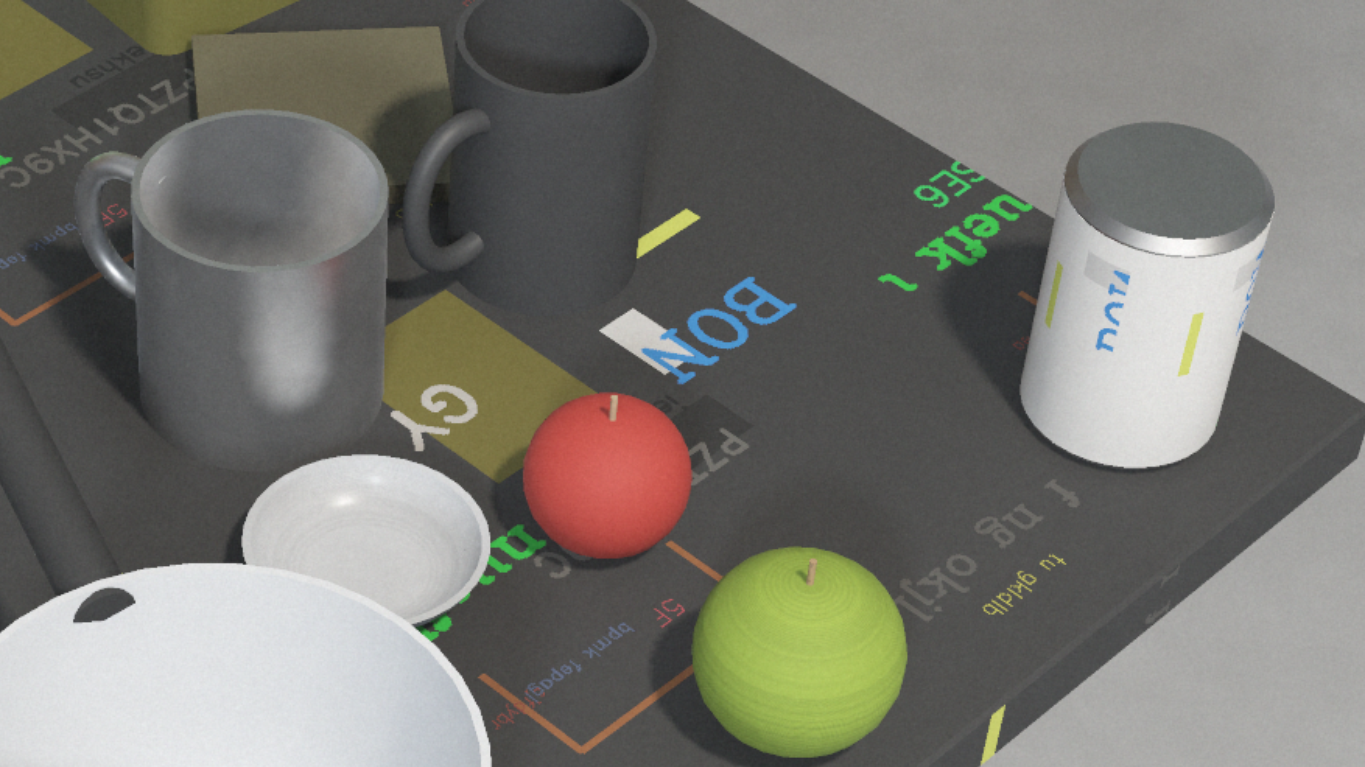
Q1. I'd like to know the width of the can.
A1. 7.2 centimeters

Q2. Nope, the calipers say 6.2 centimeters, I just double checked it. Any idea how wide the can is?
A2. 6.2 centimeters

